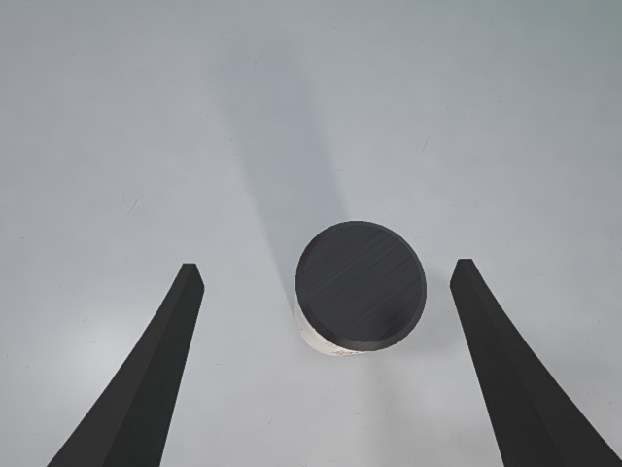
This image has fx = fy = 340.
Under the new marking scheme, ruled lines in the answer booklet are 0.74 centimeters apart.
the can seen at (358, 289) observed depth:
16.5 centimeters
